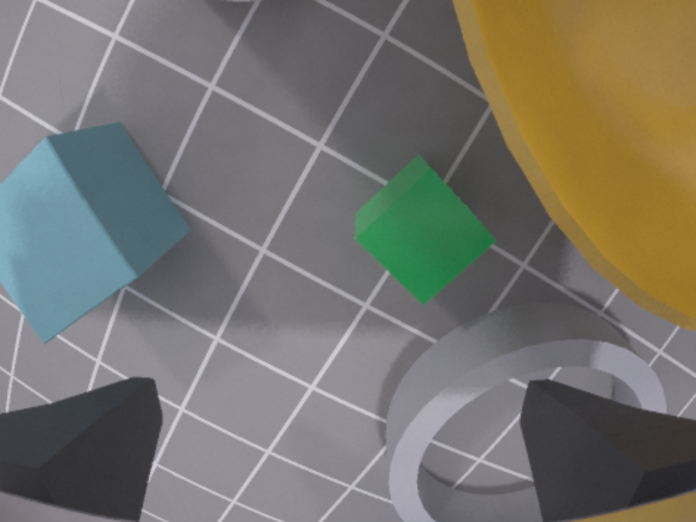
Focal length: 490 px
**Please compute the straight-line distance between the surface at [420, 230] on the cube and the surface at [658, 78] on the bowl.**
0.085 metres

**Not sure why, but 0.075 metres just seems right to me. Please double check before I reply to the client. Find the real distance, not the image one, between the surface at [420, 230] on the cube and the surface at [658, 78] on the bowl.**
0.085 metres

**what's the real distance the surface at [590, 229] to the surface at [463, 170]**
0.046 metres

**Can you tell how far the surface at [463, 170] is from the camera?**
0.129 metres

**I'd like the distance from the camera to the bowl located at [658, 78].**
0.113 metres

